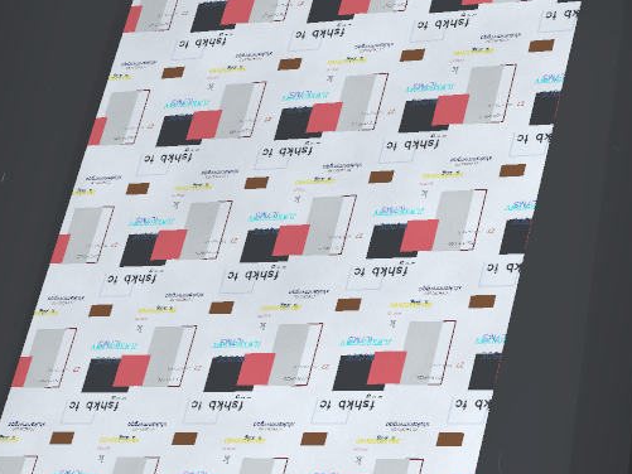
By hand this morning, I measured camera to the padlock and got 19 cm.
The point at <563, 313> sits 111 cm from the camera.
